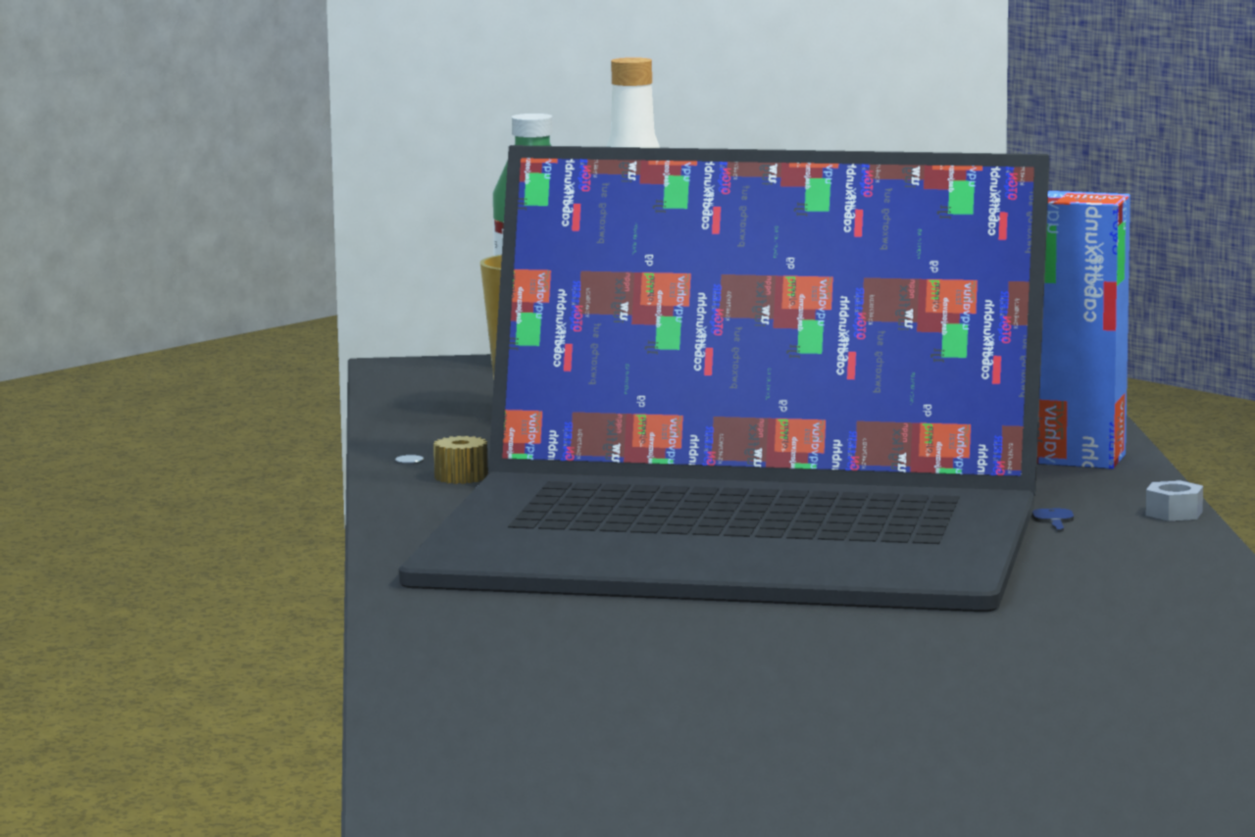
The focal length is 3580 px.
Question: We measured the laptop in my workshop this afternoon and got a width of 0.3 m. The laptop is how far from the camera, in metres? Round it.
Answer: 1.9

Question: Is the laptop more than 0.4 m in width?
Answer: Nope.

